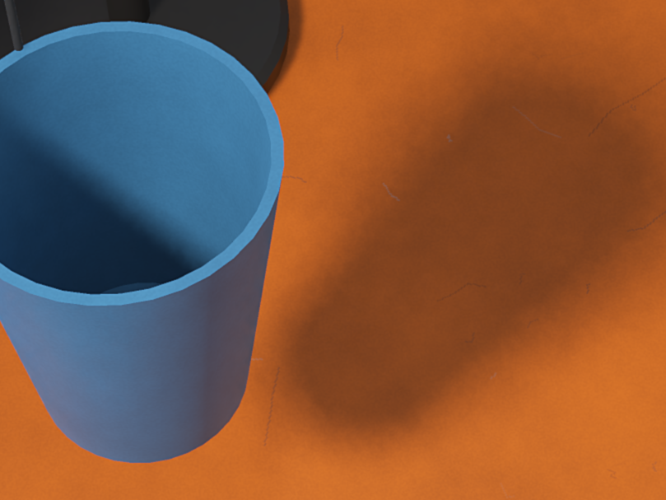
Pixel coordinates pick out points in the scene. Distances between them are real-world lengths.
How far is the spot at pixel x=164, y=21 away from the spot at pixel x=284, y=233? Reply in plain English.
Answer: Roughly 96 millimeters.
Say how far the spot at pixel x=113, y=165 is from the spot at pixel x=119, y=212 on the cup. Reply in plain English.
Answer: About 19 millimeters.
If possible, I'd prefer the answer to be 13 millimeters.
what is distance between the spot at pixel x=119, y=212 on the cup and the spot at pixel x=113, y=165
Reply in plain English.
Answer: Roughly 19 millimeters in a straight line.
